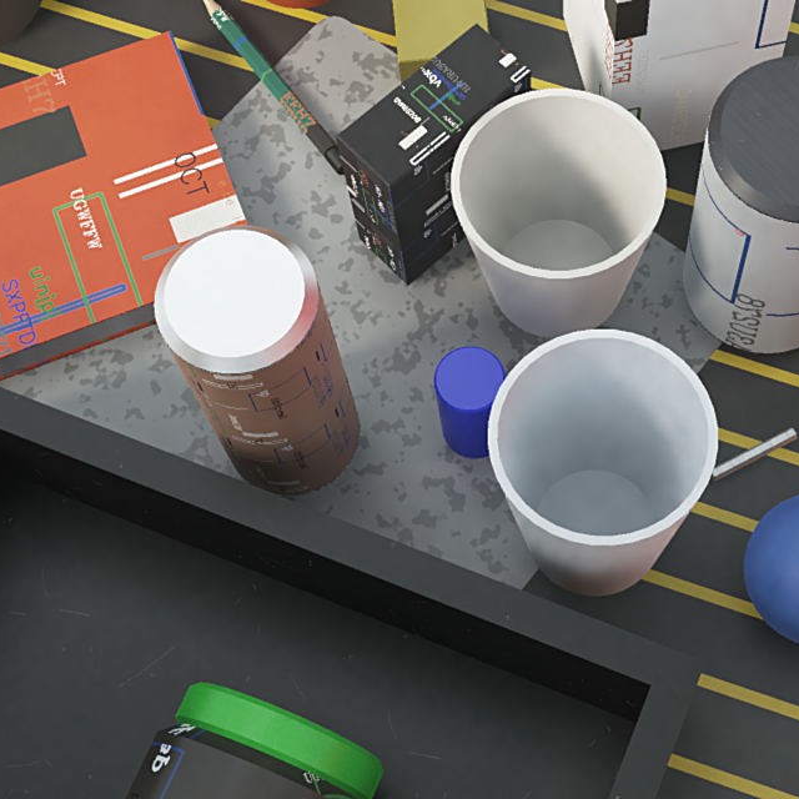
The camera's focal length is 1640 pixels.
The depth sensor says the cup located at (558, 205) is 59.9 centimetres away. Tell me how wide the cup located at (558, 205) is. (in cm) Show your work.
Distance from the camera ≈ 59.9 cm (from the question)
Opposite edges: (472, 249), (662, 163)
Apparent size = √((662 − 472)² + (249 − 163)²) = 209 px
Real size = distance from the camera × apparent size / focal length = 59.9 × 209 / 1640 = 7.6 cm
